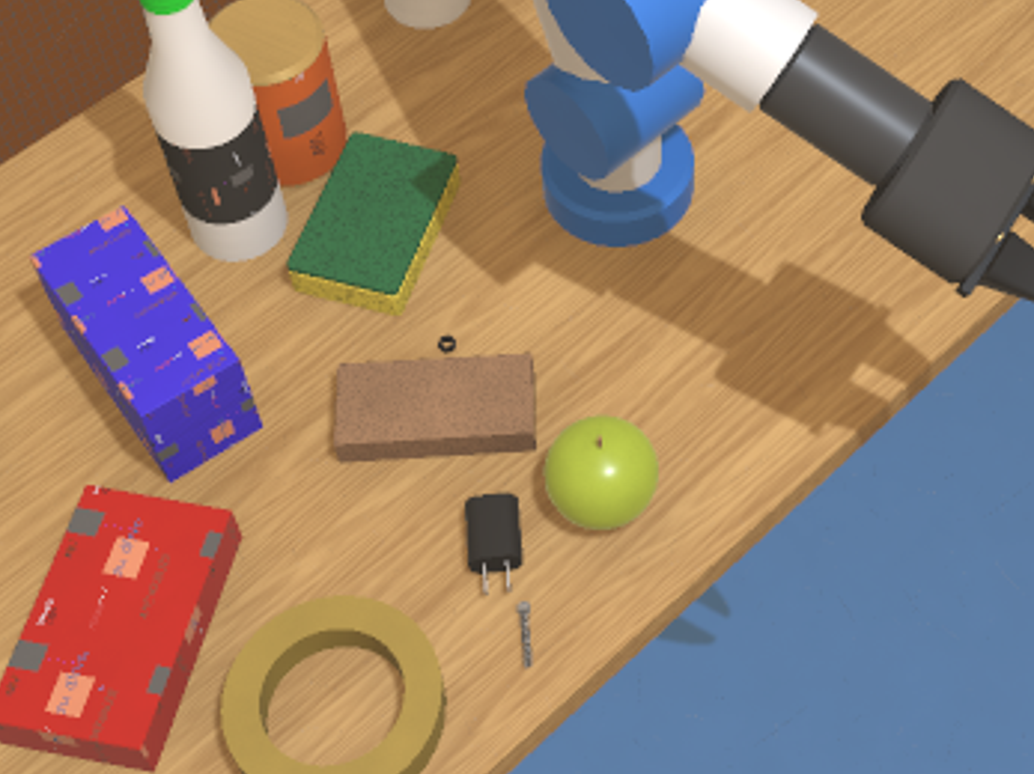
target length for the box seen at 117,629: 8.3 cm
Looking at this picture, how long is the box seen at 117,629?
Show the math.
Depth ≈ 104.0 cm
Edges: (66, 754), (162, 497)
Apparent span = √((162 - 66)² + (754 - 497)²) = 274 px
Focal length ≈ 1940 px
Physical span = depth · apparent span / focal length = 104.0 · 274 / 1940 = 14.7 cm
